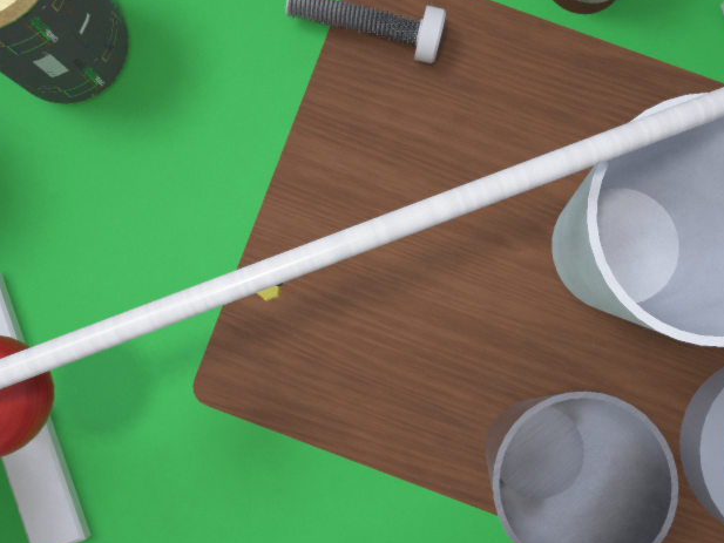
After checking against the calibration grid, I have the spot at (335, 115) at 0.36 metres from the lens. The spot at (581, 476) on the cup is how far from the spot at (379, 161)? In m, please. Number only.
0.186
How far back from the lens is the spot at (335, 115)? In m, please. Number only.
0.36
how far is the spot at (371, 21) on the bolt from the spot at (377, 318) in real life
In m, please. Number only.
0.148
